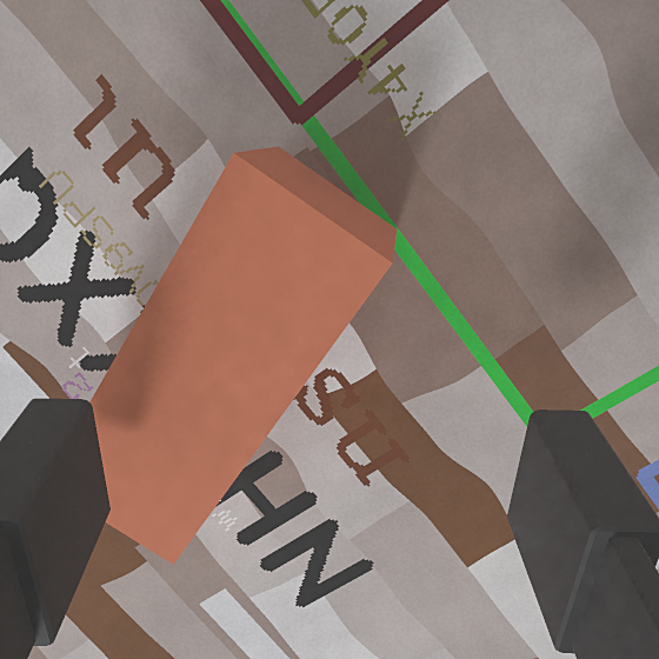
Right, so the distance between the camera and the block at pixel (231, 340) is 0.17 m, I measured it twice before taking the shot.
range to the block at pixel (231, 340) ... 0.17 m
